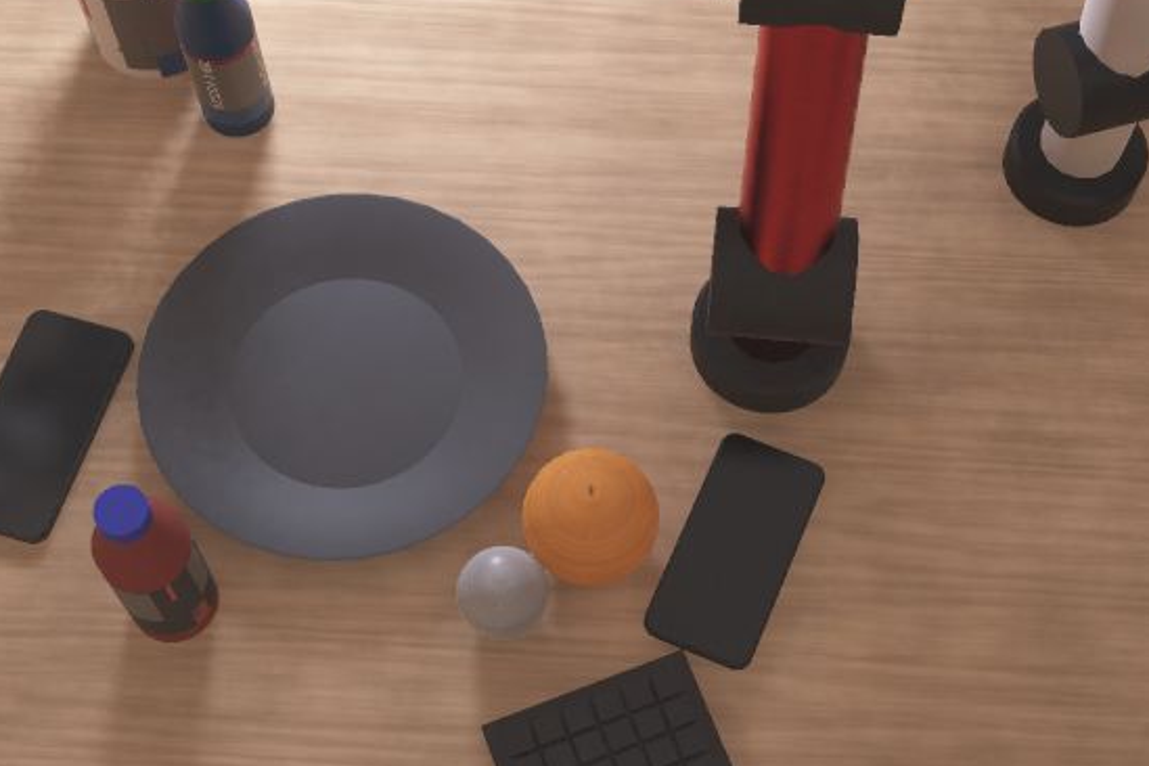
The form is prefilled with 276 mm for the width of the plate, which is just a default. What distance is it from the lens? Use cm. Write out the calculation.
Real size ≈ 26.2 cm
Edge pixels: (139, 376), (547, 376)
Size in pixels = 547 - 139 = 408 px
Focal length ≈ 1860 px
Depth = focal length × real size / size in pixels = 1860 × 26.2 / 408 = 119.4 cm
